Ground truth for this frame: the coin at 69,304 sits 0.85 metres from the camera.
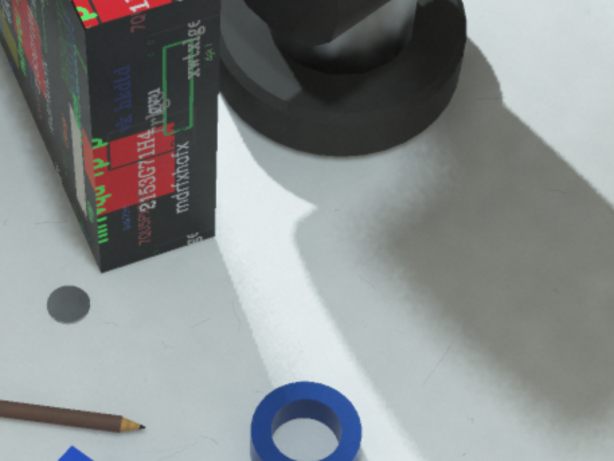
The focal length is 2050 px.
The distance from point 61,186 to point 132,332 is 0.079 metres.
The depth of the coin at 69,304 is 0.85 metres.
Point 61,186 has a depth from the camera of 0.884 metres.
